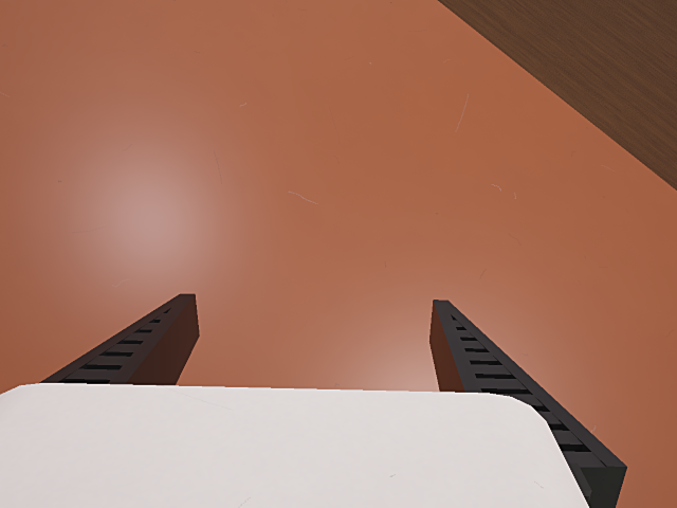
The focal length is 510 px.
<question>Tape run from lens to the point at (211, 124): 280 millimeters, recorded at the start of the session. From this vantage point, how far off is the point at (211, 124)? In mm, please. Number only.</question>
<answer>280</answer>
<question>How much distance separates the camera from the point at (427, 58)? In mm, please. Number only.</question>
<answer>340</answer>
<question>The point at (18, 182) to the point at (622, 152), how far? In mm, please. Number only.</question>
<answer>356</answer>
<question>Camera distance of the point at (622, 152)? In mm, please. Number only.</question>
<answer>336</answer>
